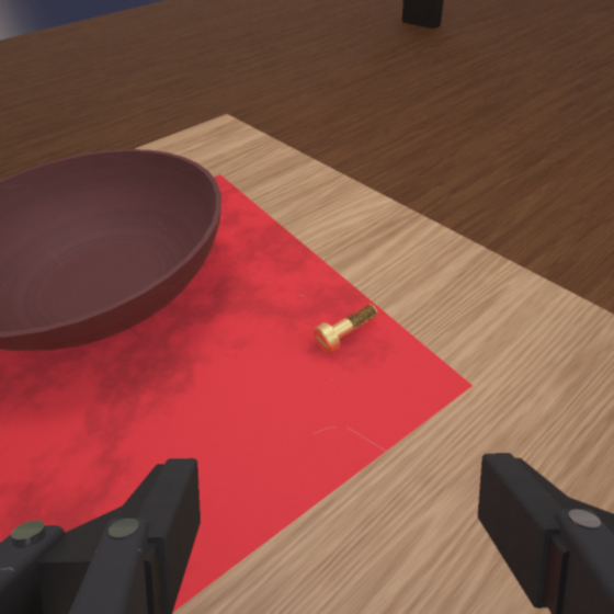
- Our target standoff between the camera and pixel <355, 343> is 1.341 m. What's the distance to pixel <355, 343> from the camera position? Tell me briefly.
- The depth is 0.233 m.
